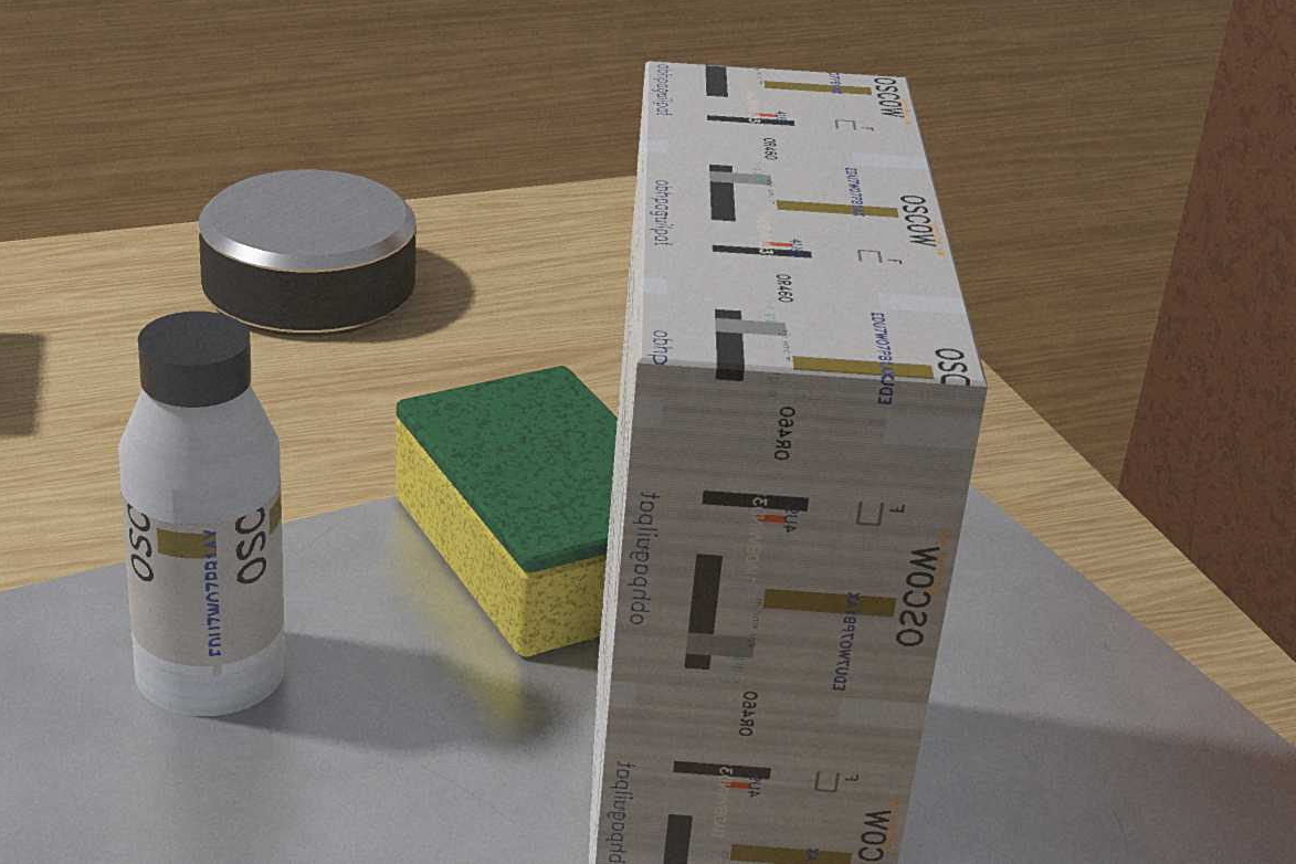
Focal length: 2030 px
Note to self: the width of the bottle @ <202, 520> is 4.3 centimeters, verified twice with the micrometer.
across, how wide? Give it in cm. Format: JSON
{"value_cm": 4.3}
